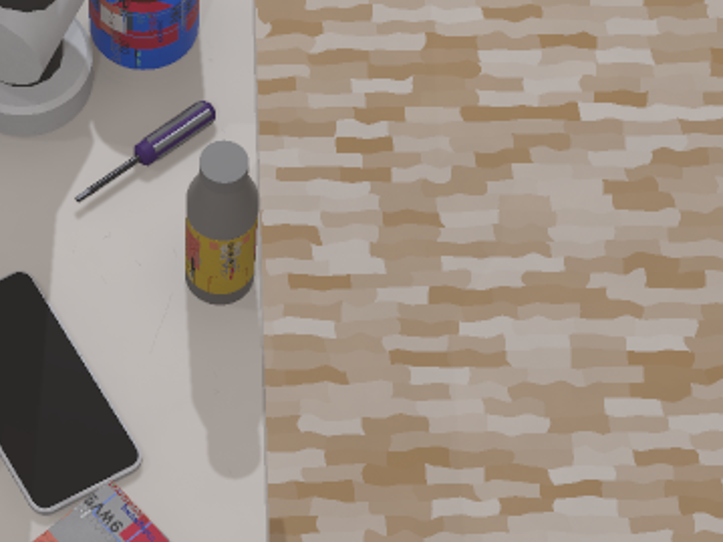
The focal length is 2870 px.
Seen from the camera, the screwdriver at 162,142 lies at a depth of 1.88 metres.
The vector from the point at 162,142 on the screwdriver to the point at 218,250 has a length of 0.13 metres.
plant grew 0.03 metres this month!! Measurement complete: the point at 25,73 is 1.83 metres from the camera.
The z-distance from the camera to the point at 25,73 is 1.83 metres.
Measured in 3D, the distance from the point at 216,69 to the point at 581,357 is 0.79 metres.
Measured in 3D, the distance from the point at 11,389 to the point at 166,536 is 0.17 metres.
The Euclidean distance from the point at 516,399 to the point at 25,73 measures 0.89 metres.
